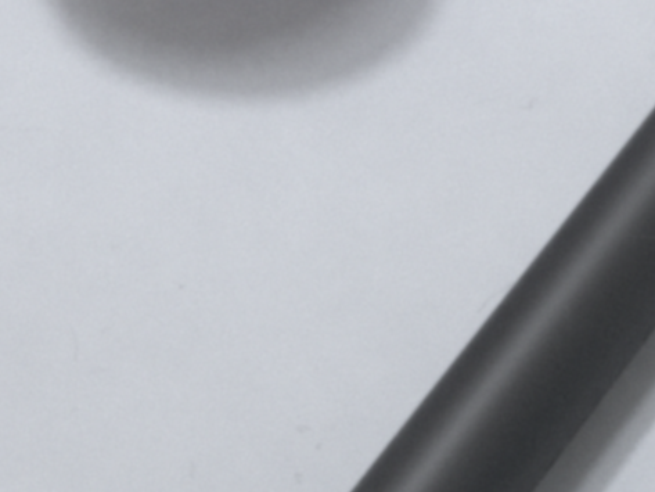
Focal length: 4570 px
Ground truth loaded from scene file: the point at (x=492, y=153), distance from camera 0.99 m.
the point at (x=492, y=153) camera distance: 0.99 m
